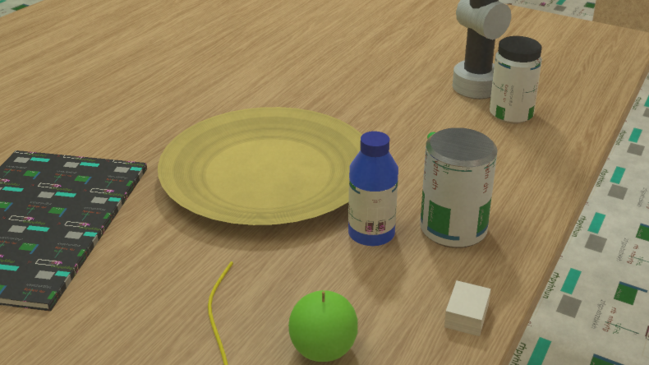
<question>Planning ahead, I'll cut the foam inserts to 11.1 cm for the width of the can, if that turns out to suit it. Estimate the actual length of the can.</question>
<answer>12.6 cm</answer>
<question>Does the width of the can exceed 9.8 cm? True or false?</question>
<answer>false</answer>
